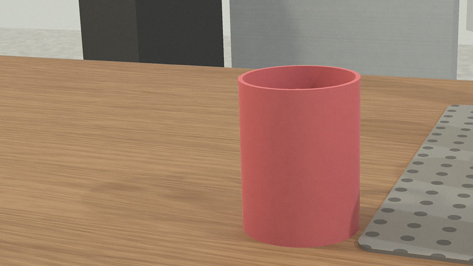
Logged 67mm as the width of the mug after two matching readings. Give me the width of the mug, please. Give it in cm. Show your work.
True size = 6.7 cm, as given
So the width is 6.7 cm.
